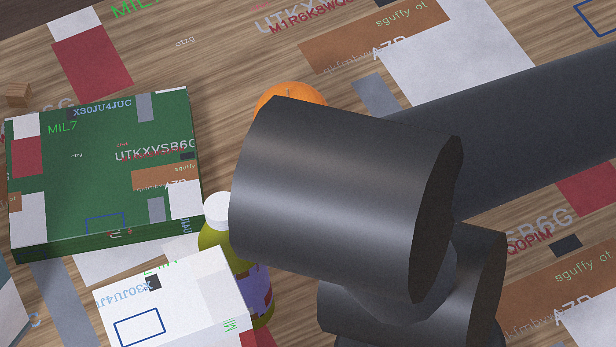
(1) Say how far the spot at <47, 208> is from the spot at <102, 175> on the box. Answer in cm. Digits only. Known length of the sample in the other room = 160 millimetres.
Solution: 5.9
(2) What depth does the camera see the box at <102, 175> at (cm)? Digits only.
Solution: 150.4
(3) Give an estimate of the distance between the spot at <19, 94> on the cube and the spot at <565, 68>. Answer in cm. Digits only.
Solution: 61.9
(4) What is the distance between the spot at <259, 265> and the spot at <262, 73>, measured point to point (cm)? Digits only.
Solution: 29.5
